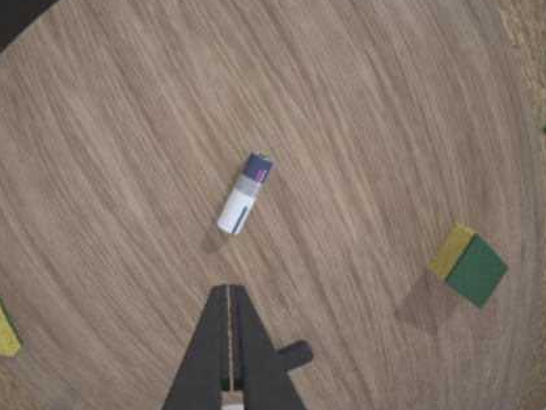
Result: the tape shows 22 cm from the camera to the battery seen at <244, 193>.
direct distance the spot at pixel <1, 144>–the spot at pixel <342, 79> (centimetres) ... 31.9
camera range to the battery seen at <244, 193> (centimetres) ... 22
